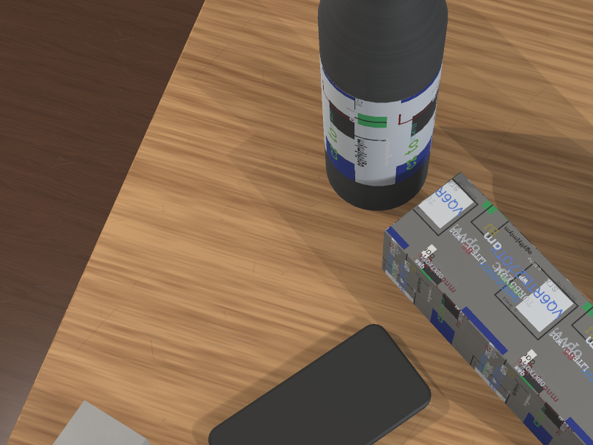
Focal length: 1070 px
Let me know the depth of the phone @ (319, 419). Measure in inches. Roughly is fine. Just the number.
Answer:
28
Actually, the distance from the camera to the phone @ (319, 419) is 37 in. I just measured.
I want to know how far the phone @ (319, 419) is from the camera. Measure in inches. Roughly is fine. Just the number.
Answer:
37
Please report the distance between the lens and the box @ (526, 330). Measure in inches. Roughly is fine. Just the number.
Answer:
35
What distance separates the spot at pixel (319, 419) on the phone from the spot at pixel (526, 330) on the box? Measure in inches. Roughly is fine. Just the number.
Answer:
8
